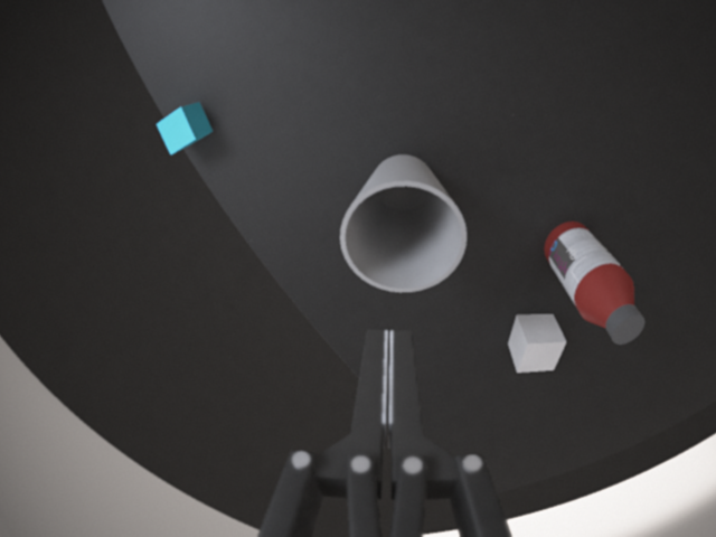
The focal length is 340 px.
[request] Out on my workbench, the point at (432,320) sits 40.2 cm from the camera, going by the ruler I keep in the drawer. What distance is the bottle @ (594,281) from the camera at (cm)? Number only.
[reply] 23.7
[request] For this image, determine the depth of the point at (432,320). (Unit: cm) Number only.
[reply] 40.2
